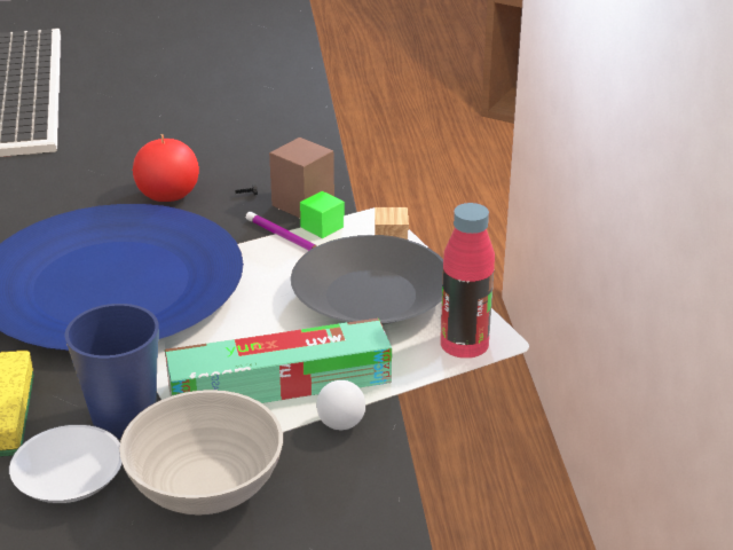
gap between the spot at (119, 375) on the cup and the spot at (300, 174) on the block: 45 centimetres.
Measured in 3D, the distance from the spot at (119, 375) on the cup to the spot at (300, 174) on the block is 45 centimetres.
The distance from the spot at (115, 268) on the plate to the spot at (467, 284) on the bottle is 44 centimetres.
